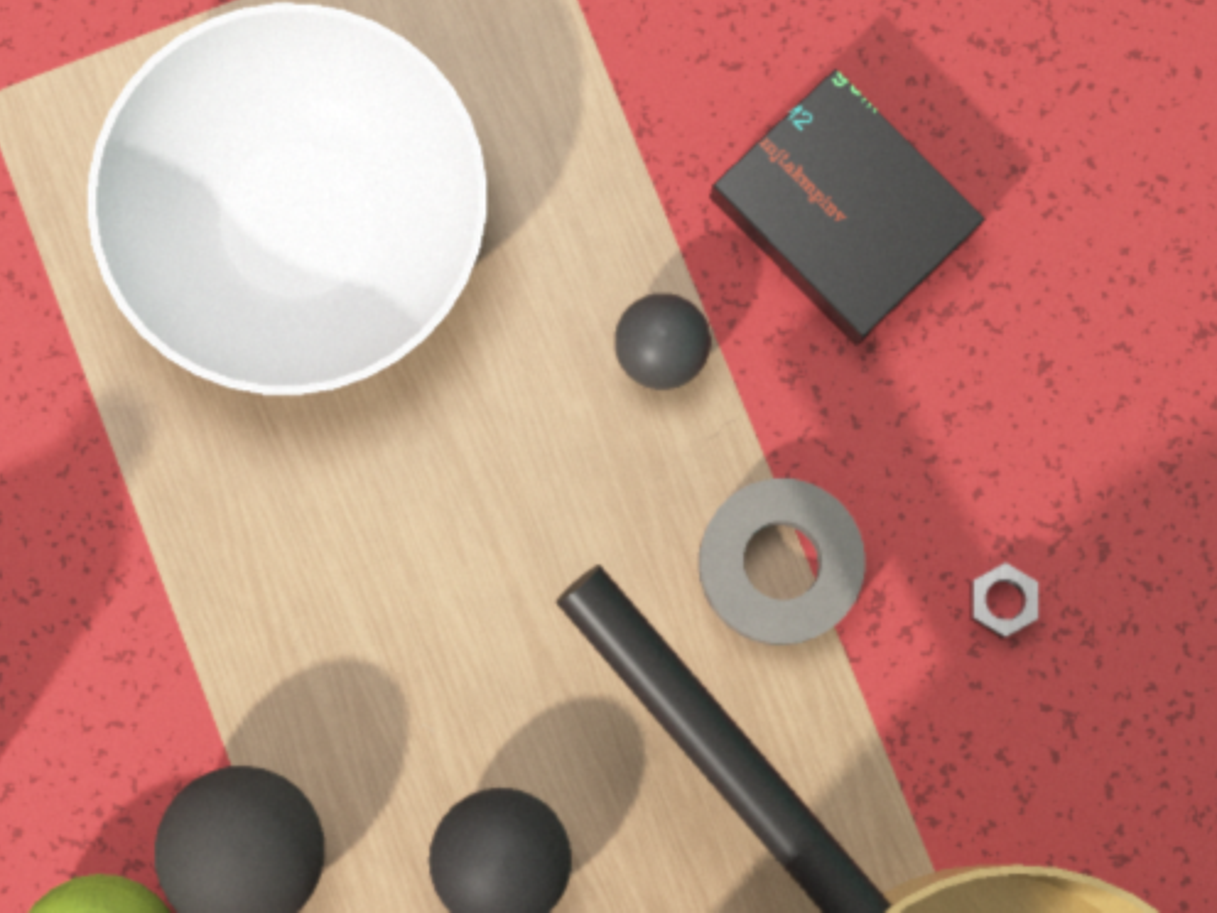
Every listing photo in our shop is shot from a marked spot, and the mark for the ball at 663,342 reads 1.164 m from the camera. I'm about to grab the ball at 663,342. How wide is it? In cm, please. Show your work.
Depth ≈ 116.4 cm, as given
Opposite edges: (614, 341), (710, 341)
Apparent size = 710 − 614 = 96 px
Focal length ≈ 2880 px
Real size = depth × apparent size ÷ focal length = 116.4 × 96 ÷ 2880 = 3.9 cm
